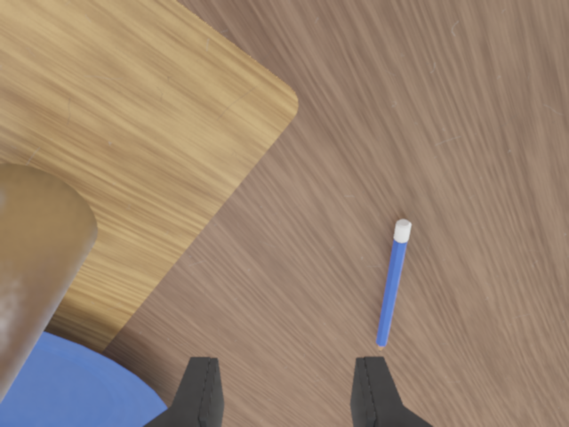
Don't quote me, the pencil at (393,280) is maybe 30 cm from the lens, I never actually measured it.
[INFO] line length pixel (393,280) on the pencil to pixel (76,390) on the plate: 27.2 cm.
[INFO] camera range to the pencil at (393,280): 23.4 cm.
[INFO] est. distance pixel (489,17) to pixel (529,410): 34 cm.
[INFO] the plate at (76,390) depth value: 32 cm.
